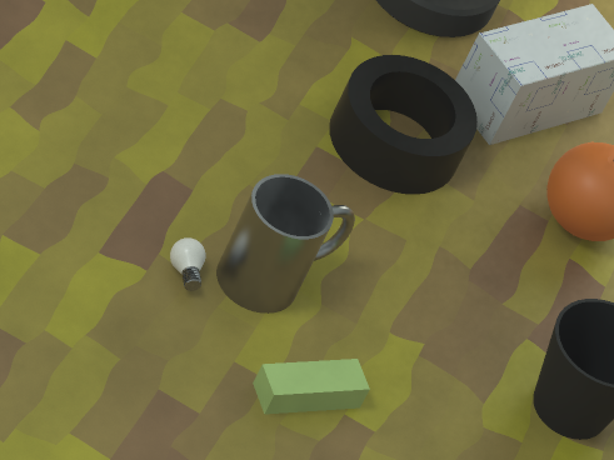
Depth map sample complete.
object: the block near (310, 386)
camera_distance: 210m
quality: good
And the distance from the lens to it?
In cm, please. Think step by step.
210m can't be right, so I'll go by the picture.
Real size ≈ 8.7 cm
Endpoints: (256, 389), (367, 382)
Size in pixels = sqrt((367 - 256)^2 + (389 - 382)^2) = 111 px
Focal length ≈ 3380 px
Distance from the camera = focal length * real size / size in pixels = 3380 * 8.7 / 111 = 264.9 cm
